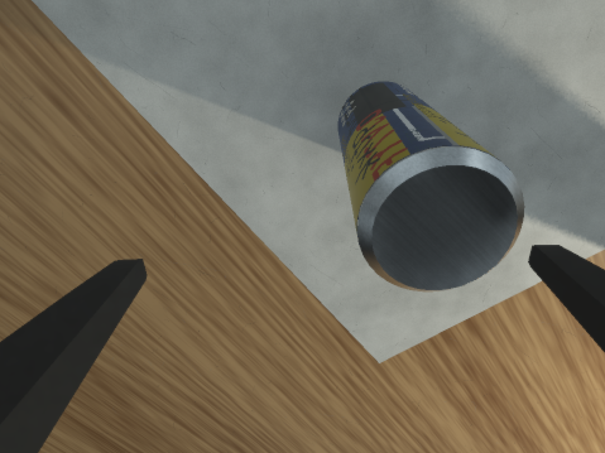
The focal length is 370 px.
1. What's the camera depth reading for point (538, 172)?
About 24 centimetres
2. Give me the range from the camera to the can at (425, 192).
About 10.6 centimetres
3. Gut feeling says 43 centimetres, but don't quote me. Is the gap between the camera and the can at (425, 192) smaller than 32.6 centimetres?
Yes
